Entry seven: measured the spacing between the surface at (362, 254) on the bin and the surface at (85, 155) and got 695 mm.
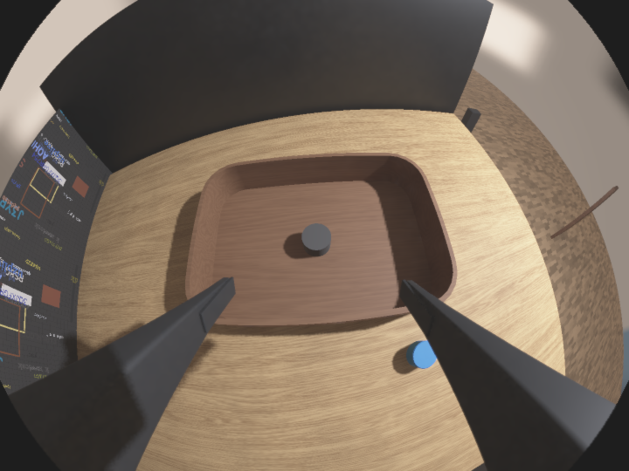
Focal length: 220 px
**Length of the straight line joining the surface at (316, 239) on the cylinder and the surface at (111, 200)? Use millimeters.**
around 524 mm

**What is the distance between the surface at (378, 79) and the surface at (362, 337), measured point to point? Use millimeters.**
around 505 mm

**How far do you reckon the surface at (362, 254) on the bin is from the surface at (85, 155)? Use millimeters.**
695 mm

